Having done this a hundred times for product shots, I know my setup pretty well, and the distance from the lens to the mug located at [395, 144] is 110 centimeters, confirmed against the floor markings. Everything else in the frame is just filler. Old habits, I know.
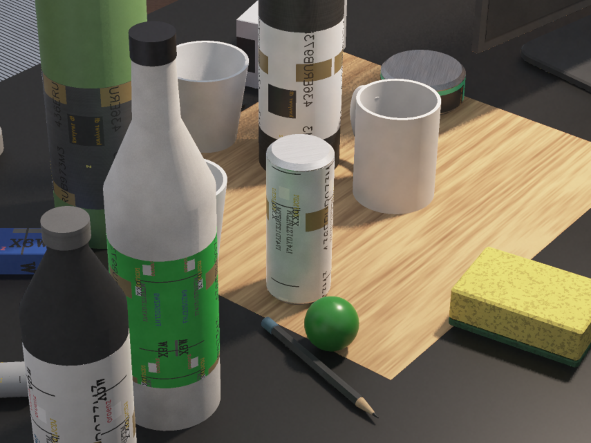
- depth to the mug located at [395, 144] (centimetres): 110
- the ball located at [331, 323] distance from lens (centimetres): 96.9
